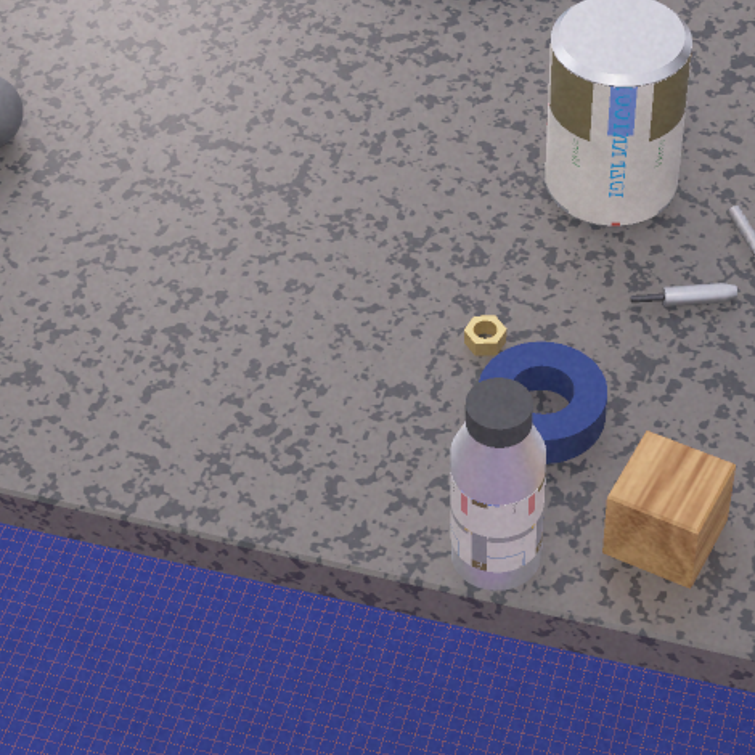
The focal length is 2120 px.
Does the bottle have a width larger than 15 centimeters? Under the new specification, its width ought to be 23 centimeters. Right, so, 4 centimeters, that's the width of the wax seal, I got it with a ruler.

no

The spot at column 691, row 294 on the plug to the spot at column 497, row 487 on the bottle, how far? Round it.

It comes to 22 centimeters.

